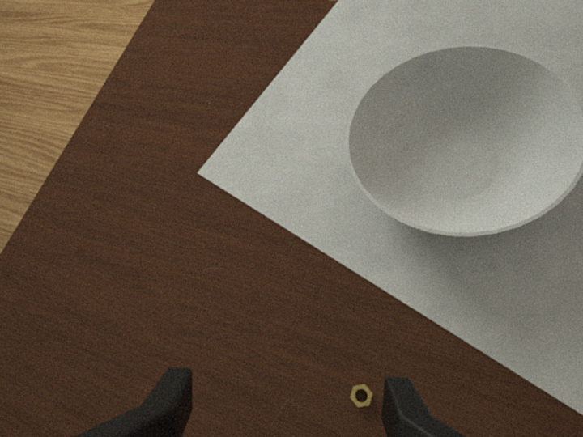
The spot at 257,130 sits 49 centimetres from the camera.
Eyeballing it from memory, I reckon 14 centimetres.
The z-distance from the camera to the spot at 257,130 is 49 centimetres.
